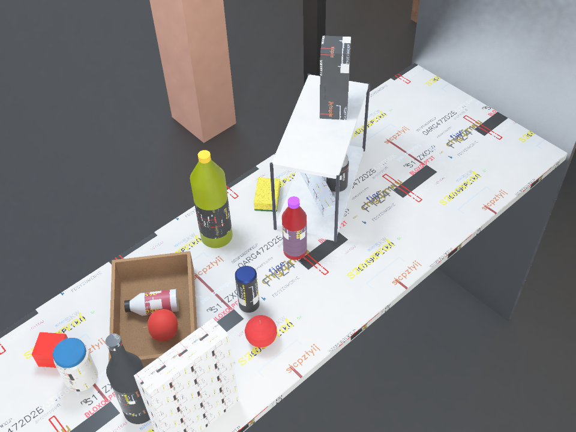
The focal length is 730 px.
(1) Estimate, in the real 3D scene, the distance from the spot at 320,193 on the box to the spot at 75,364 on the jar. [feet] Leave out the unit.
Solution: 2.6
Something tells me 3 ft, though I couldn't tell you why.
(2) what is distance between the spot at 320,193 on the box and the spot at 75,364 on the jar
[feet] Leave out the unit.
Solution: 2.6
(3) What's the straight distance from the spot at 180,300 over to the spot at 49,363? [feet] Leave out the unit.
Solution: 1.1
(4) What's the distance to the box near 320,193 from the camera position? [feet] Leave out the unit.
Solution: 6.7
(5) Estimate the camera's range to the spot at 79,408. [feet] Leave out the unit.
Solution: 5.5
